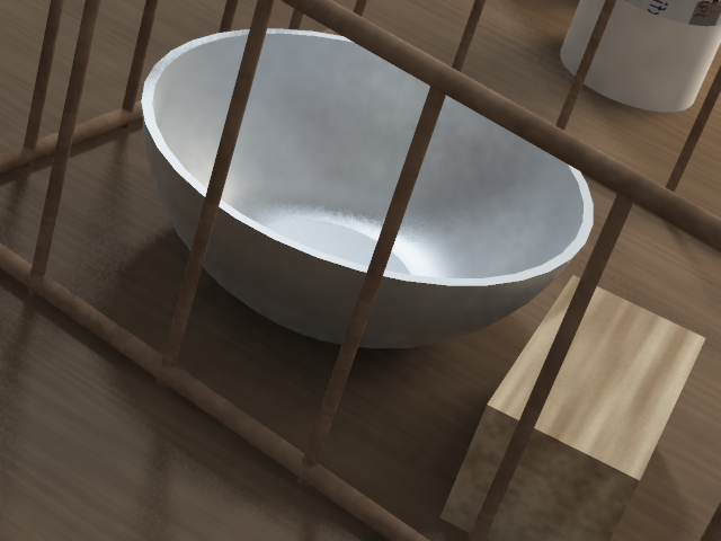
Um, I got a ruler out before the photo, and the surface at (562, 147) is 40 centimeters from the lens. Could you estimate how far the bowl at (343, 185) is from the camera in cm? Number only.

62.6

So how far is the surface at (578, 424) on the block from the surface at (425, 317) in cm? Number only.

6.3

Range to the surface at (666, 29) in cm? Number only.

77

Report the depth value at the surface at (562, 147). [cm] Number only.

40

